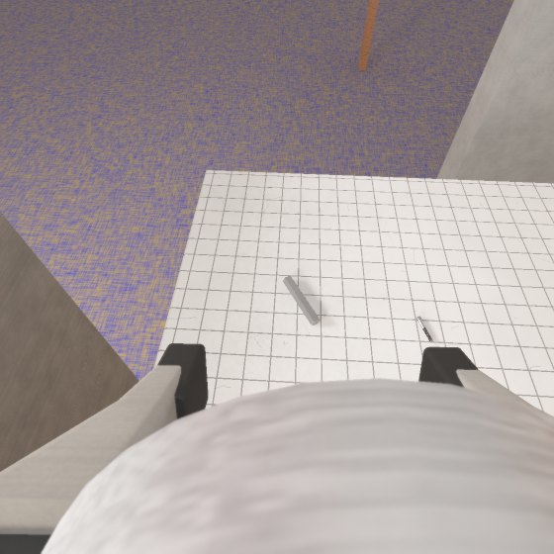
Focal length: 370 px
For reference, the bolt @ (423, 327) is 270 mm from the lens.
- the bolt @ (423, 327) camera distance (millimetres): 270
